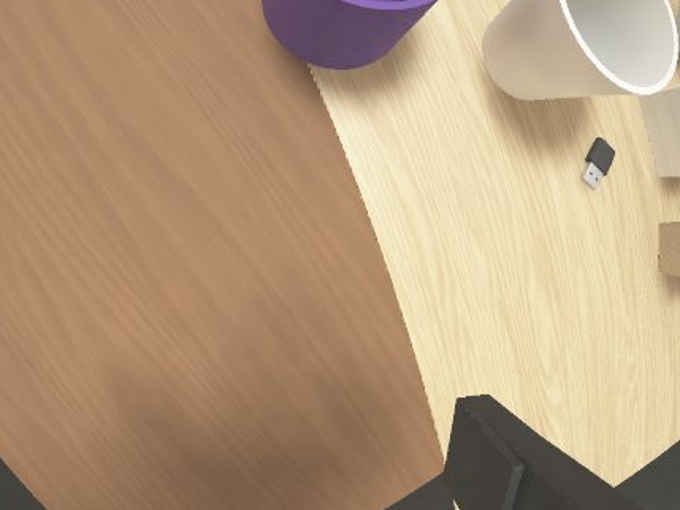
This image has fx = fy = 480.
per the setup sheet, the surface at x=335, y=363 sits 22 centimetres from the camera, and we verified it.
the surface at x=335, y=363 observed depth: 22 centimetres
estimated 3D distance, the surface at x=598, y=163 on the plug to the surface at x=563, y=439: 16 centimetres
